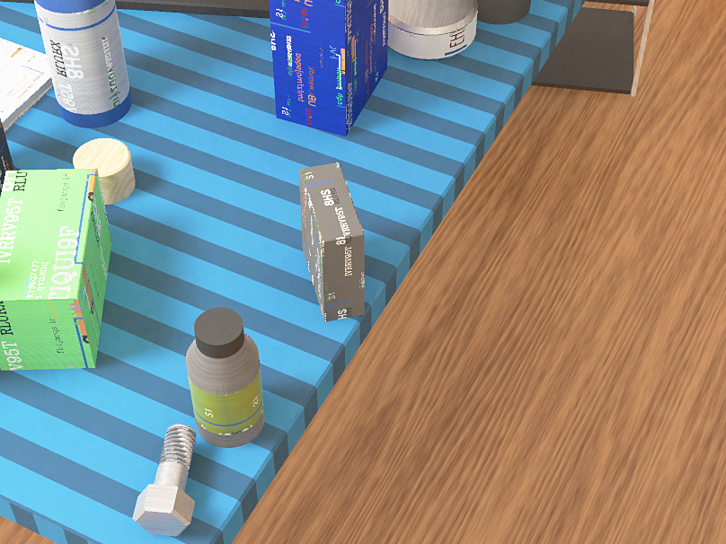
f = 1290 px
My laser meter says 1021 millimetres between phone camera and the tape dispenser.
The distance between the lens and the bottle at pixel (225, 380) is 792 millimetres.
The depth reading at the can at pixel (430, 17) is 1096 millimetres.
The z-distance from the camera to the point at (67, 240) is 866 millimetres.
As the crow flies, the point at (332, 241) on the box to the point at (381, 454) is 1076 millimetres.
